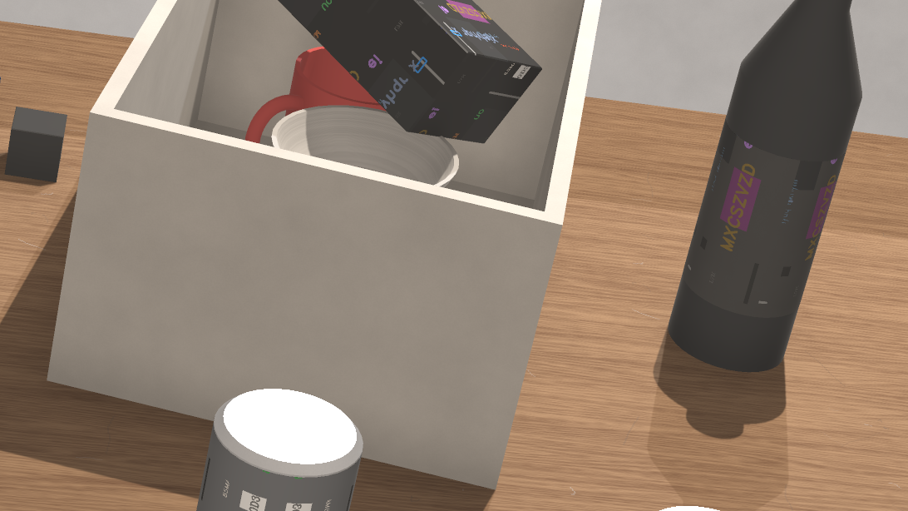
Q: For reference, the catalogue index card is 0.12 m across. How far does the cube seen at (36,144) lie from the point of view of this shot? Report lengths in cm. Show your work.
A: Physical size ≈ 3.4 cm
Edge pixels: (9, 140), (62, 148)
Apparent size = √((62 - 9)² + (148 - 140)²) = 54 px
Focal length ≈ 2620 px
Depth = focal length · physical size / apparent size = 2620 · 3.4 / 54 = 165.0 cm
